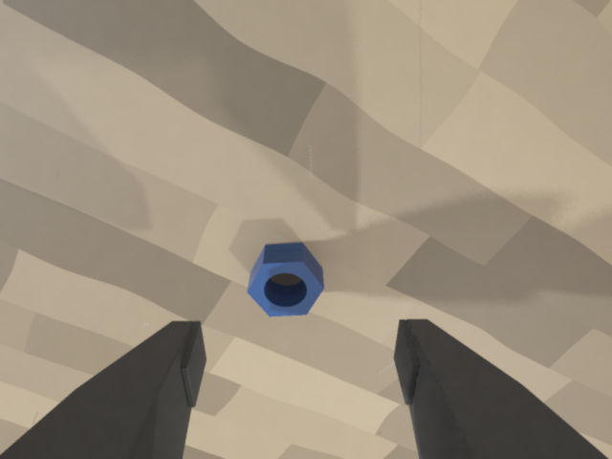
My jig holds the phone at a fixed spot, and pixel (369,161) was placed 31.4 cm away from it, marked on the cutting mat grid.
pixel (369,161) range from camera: 31.4 cm
